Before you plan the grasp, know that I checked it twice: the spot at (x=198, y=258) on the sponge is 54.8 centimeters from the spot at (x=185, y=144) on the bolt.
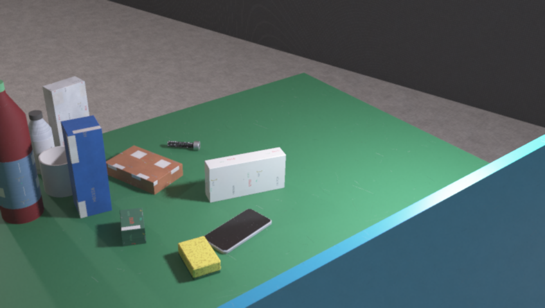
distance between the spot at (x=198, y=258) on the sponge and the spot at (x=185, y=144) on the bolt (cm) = 54.8
